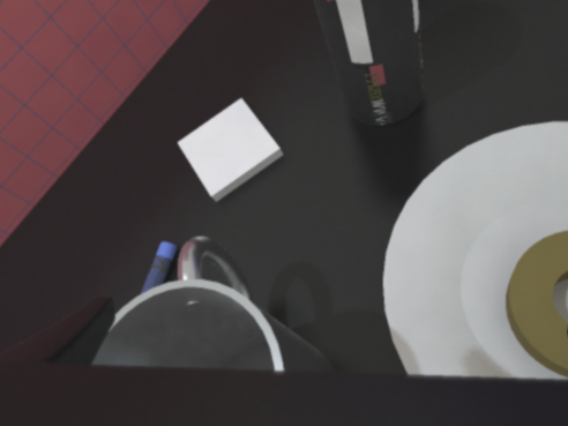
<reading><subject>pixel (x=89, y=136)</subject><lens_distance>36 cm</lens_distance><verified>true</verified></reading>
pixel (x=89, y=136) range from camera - 36 cm
